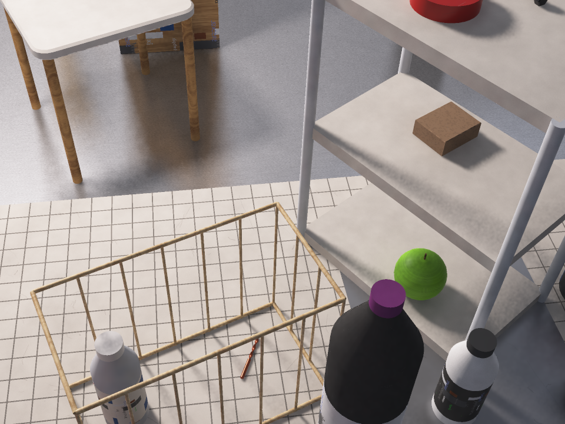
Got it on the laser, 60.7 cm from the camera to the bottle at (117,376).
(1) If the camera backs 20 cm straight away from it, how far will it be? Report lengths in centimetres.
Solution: That comes to 80.7 cm.
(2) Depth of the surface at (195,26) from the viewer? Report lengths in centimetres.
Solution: The surface at (195,26) is at a depth of 193.7 cm.
